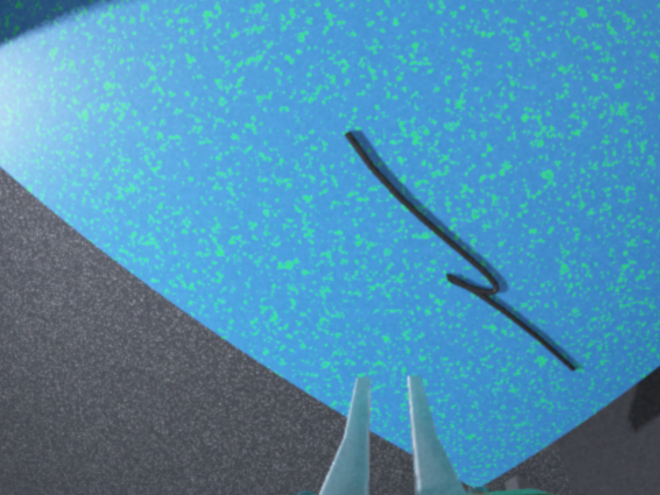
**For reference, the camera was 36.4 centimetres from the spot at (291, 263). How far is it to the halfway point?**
18.2 centimetres

